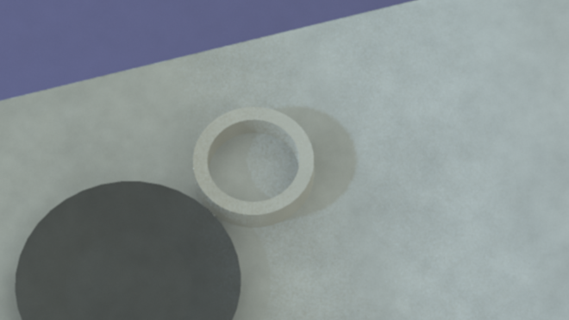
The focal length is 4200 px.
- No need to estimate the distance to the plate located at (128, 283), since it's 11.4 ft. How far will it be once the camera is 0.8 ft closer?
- 10.6 ft
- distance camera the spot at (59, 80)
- approximately 14.9 ft
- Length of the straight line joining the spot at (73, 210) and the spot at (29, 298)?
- approximately 0.3 ft
